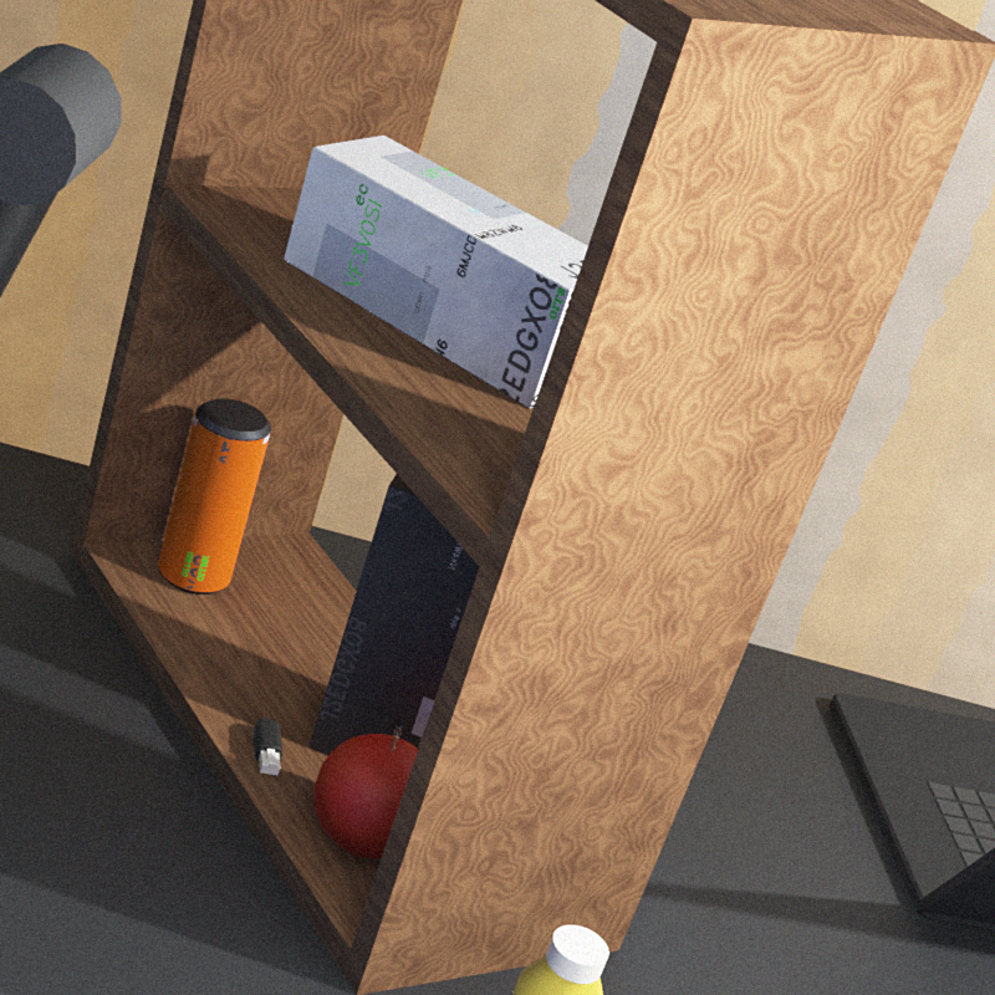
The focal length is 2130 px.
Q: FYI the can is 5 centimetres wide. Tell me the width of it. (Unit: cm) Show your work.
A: True span ≈ 5.0 cm (as stated)
There's nothing to calculate: the width is 5.0 cm.
